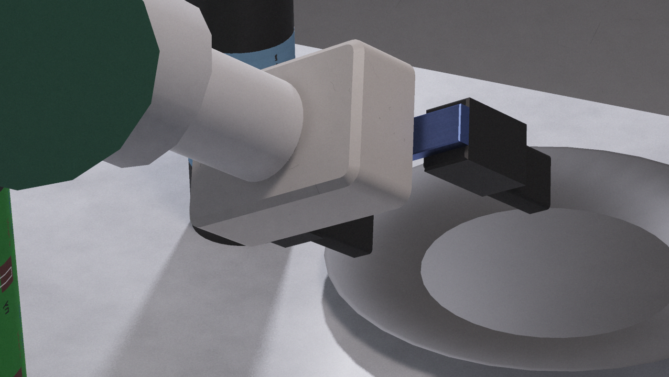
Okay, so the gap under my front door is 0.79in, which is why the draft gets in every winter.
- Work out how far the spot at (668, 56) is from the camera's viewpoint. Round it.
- approximately 128in
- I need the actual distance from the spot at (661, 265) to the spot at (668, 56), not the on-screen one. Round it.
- approximately 78in
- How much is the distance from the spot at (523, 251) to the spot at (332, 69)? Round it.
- approximately 16in
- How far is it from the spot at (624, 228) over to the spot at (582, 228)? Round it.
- approximately 1in
